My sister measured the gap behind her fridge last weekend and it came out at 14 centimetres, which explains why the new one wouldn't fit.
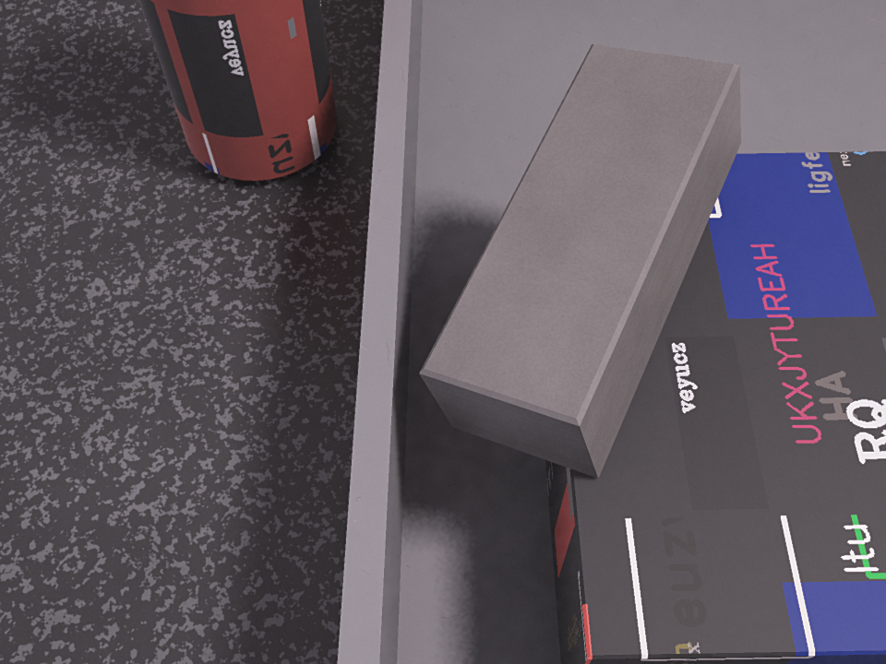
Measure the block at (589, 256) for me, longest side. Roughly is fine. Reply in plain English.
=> Estimated 13 centimetres.
